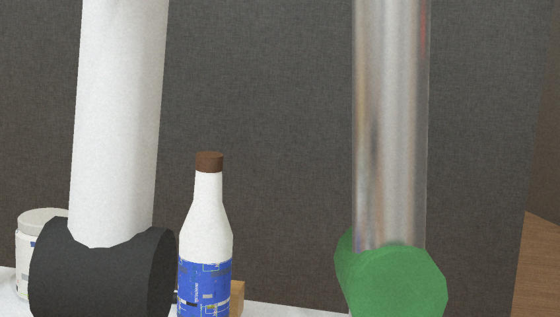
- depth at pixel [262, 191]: 1468mm
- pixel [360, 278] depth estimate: 850mm
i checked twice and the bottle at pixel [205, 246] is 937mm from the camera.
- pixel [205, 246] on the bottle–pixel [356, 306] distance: 183mm
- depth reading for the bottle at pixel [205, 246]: 937mm
